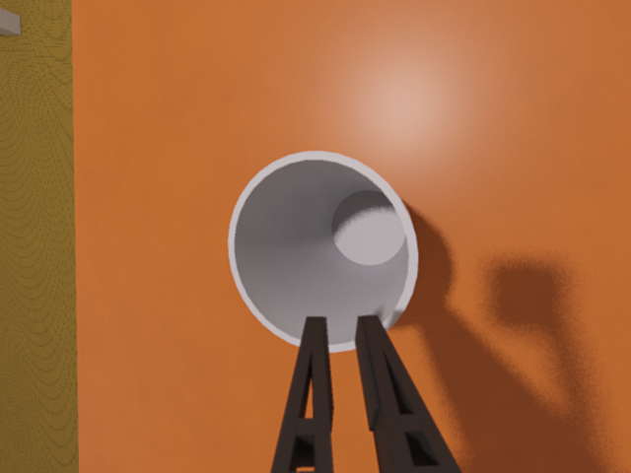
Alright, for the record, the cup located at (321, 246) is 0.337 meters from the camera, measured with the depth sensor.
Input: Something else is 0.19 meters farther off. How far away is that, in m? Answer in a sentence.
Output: That would be 0.527 meters.
